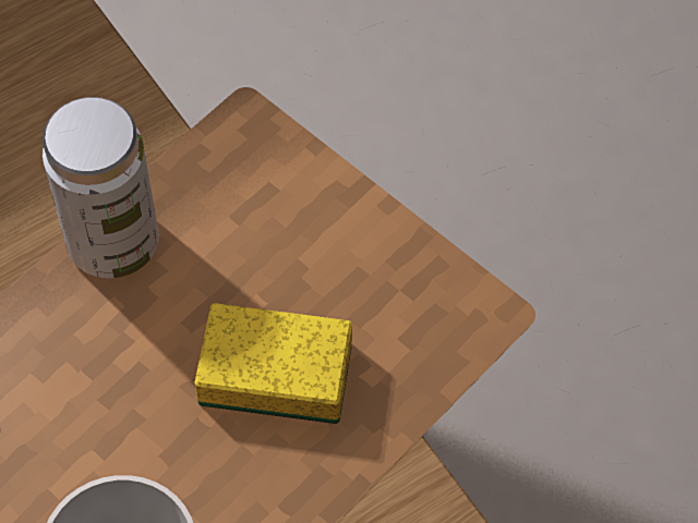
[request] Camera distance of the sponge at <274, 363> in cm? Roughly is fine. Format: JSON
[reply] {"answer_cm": 116}
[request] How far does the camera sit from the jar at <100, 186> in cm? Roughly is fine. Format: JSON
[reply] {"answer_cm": 113}
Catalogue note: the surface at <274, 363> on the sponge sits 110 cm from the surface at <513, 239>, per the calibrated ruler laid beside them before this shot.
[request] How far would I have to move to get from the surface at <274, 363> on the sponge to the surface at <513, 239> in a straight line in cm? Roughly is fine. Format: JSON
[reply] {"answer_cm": 110}
